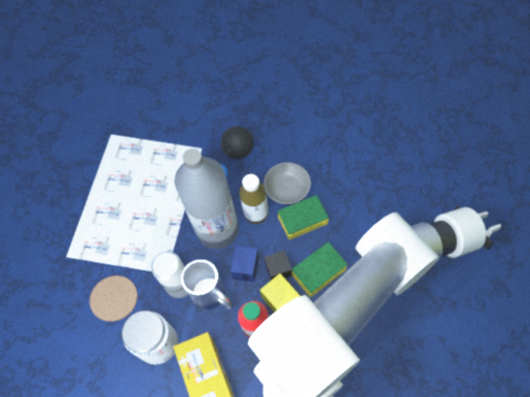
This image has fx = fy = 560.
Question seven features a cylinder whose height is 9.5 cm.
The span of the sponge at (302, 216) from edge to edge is 6.4 cm.
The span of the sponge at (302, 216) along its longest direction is 9.3 cm.
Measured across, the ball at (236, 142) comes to 6.8 cm.
